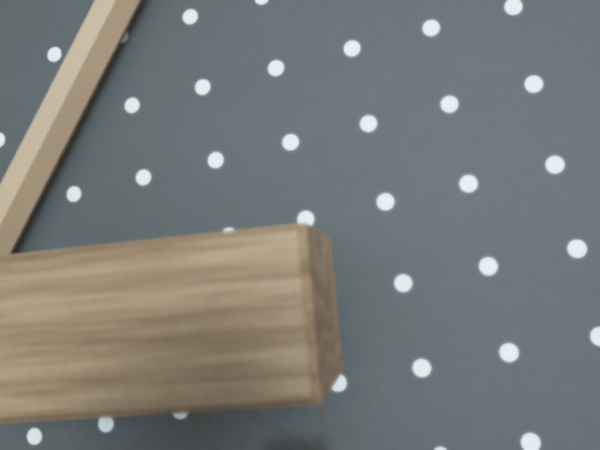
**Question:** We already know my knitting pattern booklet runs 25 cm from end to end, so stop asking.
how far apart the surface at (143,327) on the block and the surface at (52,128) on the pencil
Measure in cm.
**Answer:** 6.4 cm

